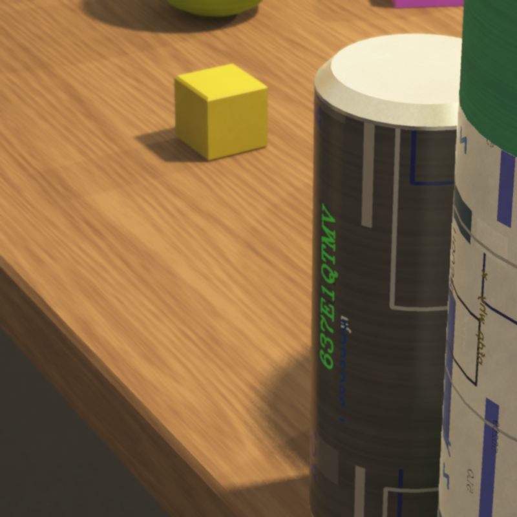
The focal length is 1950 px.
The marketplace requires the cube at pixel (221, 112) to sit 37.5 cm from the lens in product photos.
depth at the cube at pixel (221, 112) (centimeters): 73.3
